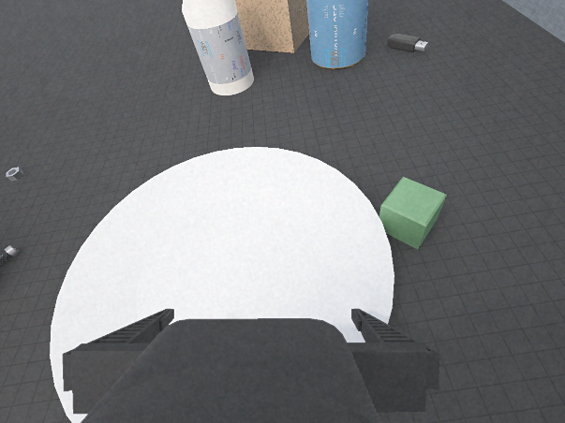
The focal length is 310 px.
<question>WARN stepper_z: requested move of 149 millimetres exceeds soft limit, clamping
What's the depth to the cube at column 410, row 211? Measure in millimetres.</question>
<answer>approximately 196 millimetres</answer>
